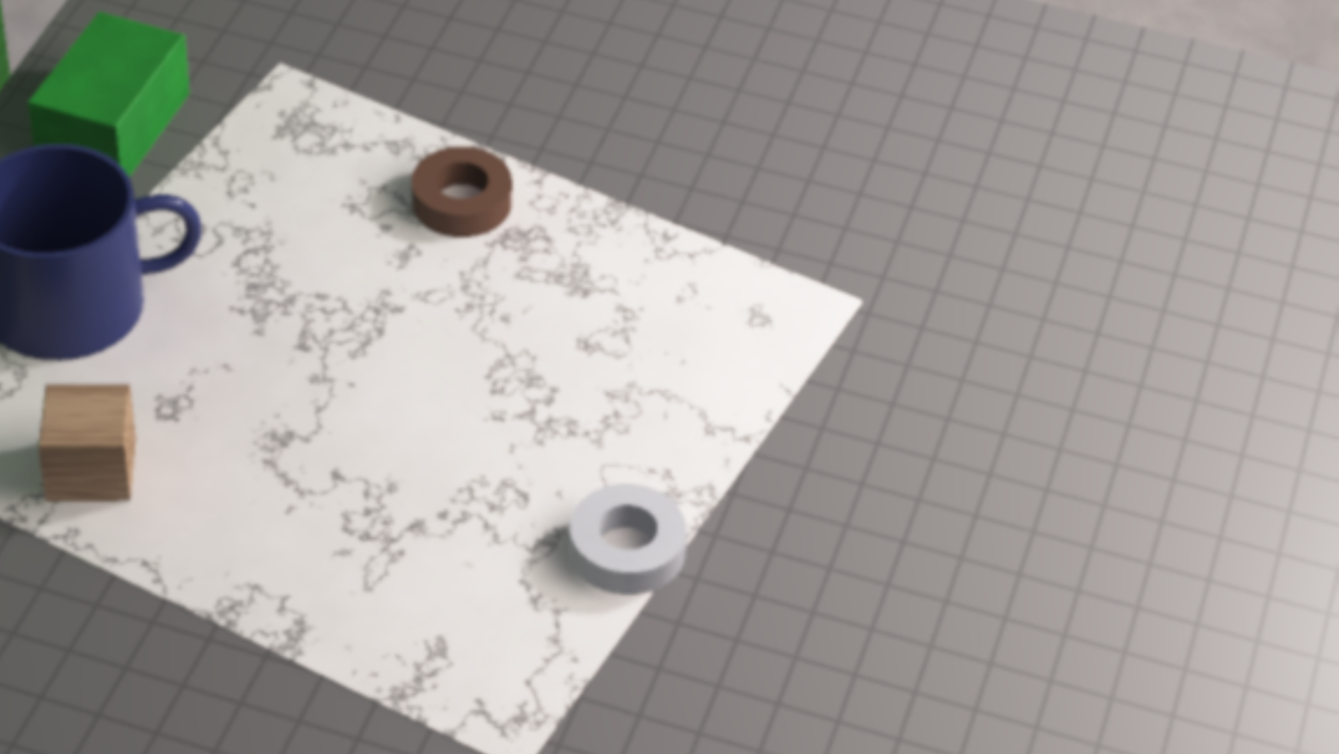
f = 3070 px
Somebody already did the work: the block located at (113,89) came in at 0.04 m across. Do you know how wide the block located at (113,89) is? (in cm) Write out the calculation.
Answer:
Physical size = 4.0 cm (from the question)
No estimate is needed, so the answer is 4.0 cm.
